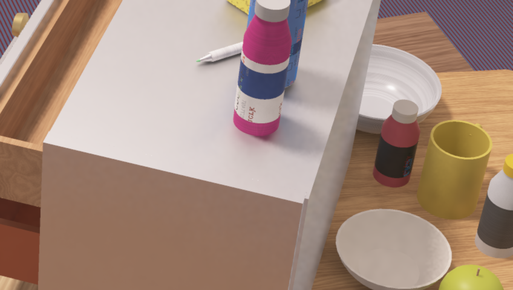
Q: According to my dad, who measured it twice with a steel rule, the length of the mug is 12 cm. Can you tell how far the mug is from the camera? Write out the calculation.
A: Actual size = 12.0 cm (given)
Edge pixels: (443, 218), (465, 121)
Size in pixels = √((465 − 443)² + (218 − 121)²) = 99 px
Focal length ≈ 1580 px
Depth = focal length × actual size ÷ size in pixels = 1580 × 12.0 ÷ 99 = 191.5 cm
